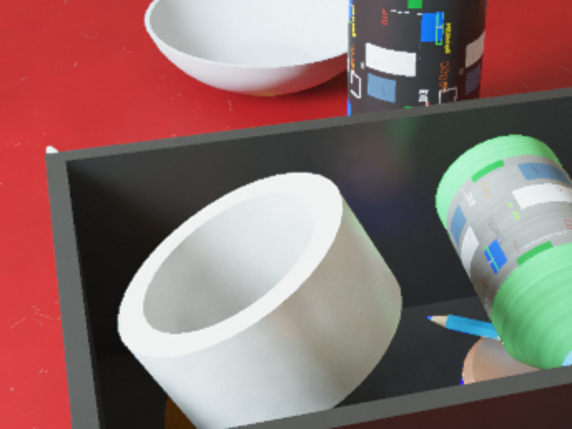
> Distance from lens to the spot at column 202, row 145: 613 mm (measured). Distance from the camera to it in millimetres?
613 mm
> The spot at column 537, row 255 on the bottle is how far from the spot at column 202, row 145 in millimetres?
Around 187 mm
